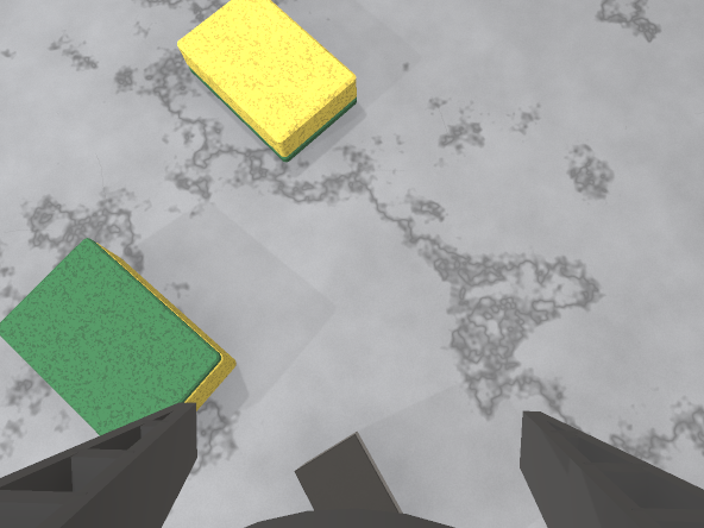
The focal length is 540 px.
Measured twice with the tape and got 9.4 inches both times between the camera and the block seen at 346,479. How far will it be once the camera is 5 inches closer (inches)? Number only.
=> 4.4
